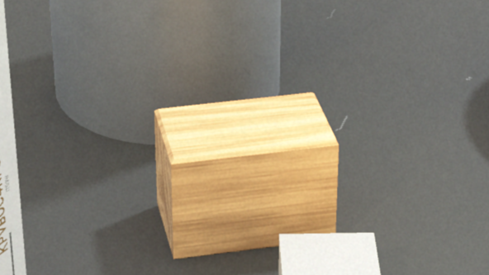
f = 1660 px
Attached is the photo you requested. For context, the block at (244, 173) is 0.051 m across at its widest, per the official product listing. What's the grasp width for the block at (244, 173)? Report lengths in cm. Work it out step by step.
True size = 5.1 cm, as given
No estimate is needed, so the answer is 5.1 cm.
